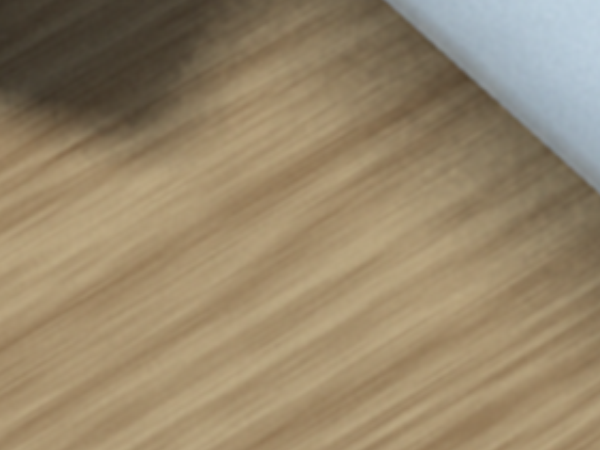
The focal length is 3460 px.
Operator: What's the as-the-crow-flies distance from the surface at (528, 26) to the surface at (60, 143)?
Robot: 42.3 cm
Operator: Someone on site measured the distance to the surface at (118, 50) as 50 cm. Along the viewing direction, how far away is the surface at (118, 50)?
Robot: 50 cm
